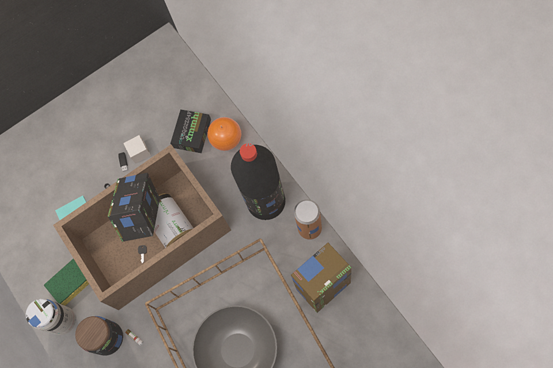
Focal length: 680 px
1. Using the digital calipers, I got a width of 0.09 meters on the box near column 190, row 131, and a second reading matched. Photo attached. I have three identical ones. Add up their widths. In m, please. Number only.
0.27
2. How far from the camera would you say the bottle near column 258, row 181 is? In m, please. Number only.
1.52
